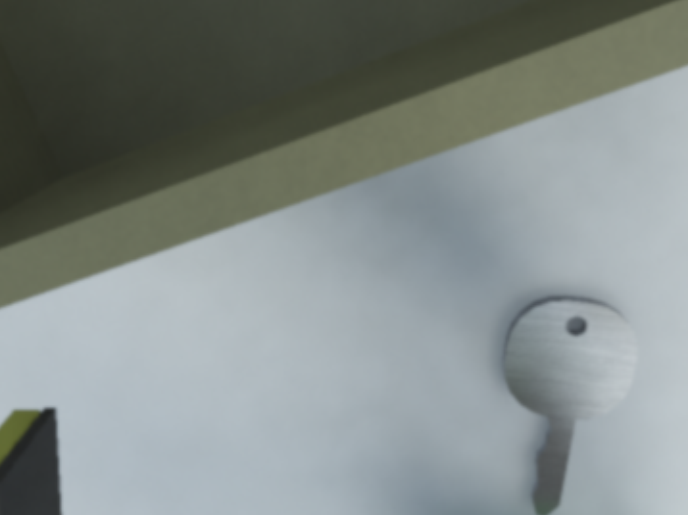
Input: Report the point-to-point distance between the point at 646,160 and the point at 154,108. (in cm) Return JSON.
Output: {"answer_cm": 9}
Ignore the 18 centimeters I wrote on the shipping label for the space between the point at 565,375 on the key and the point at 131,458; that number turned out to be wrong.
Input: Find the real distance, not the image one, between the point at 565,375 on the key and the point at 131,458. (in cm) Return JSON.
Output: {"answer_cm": 9.1}
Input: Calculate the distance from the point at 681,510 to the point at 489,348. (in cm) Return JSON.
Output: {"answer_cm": 5.2}
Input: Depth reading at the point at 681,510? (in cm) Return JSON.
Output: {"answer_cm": 17.1}
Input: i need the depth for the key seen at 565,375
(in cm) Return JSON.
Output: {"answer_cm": 16}
